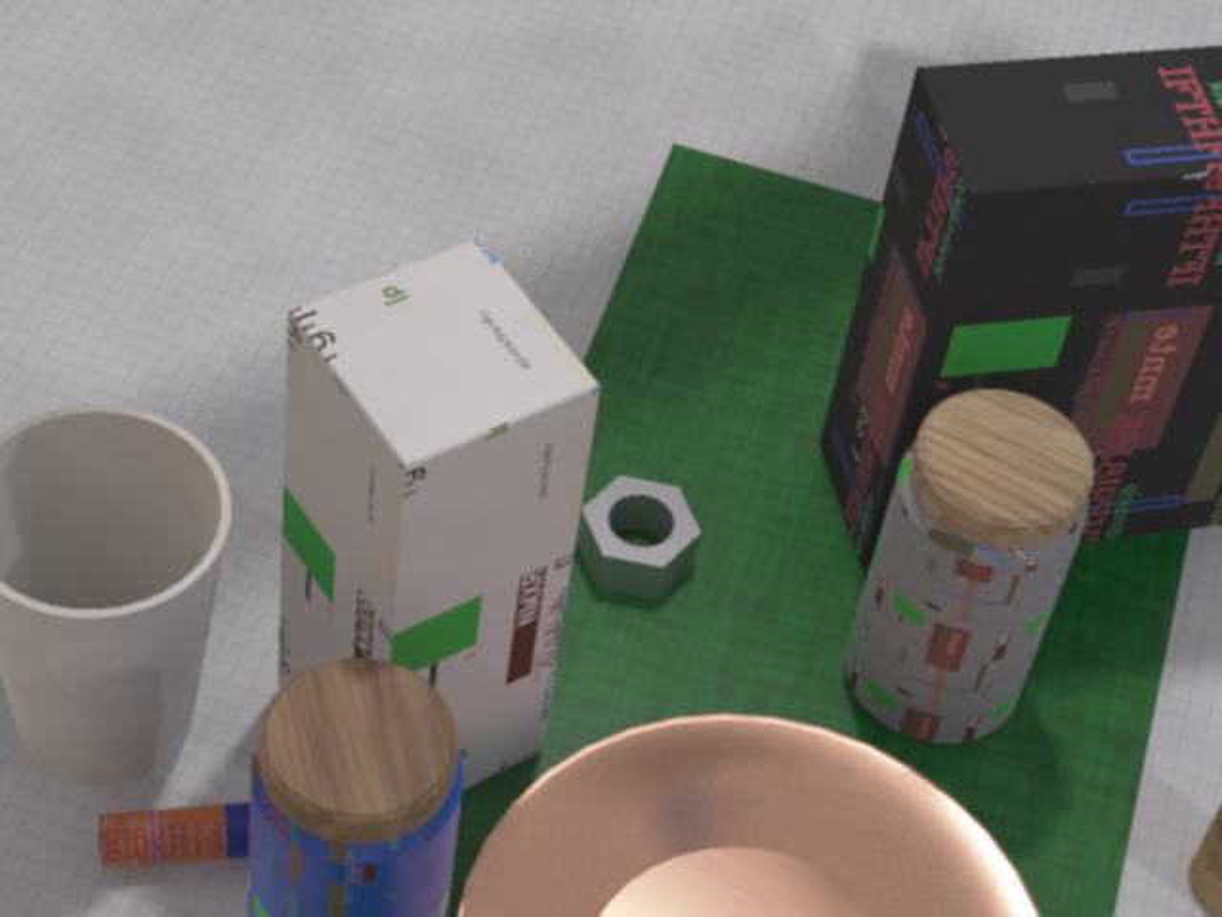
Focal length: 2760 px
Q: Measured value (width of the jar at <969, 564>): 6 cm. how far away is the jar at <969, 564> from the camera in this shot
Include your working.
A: Real size ≈ 6.0 cm (from the question)
Edges: (880, 537), (1056, 595)
Size in pixels = sqrt((1056 - 880)^2 + (595 - 537)^2) = 185 px
Depth = focal length * real size / size in pixels = 2760 * 6.0 / 185 = 89.5 cm
